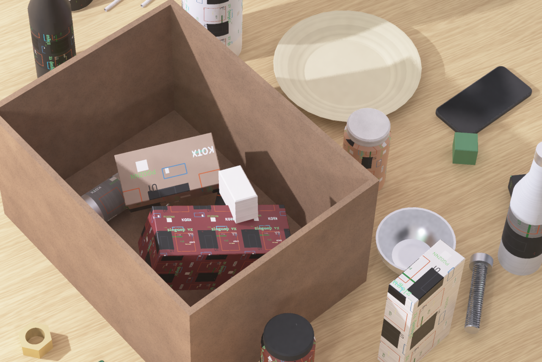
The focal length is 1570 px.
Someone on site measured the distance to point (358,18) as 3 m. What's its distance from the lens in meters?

3

